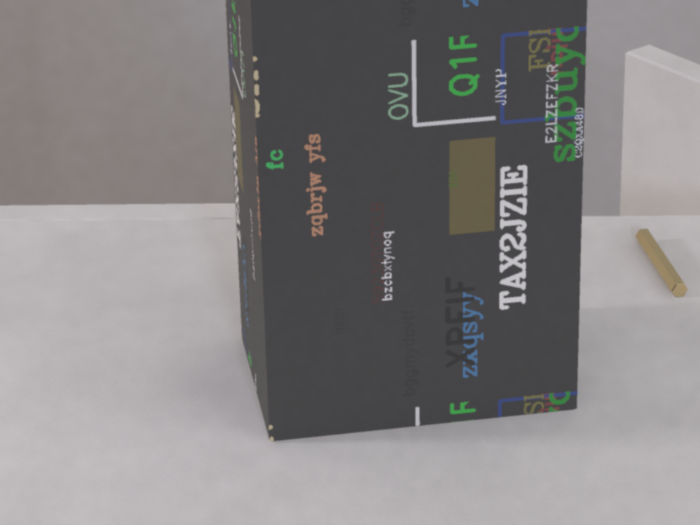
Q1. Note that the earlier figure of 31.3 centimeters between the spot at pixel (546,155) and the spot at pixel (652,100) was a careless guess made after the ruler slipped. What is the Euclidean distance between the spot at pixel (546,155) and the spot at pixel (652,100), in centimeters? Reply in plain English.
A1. Somewhere around 31.7 cm.

